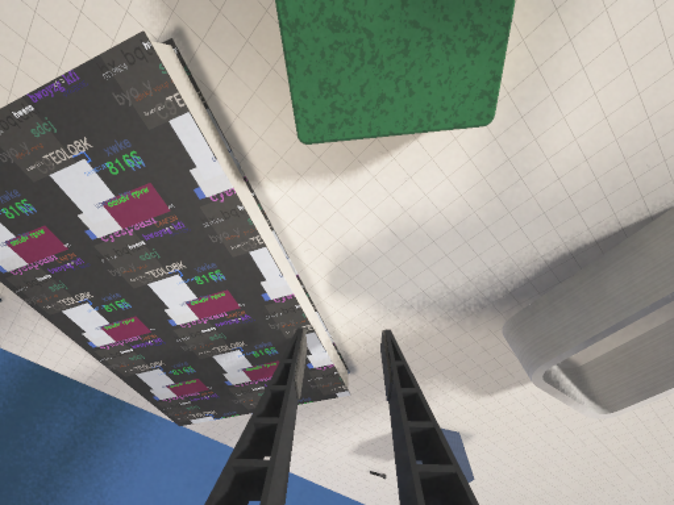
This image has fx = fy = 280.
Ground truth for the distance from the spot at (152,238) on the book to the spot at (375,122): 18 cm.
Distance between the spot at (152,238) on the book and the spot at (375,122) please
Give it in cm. 18 cm
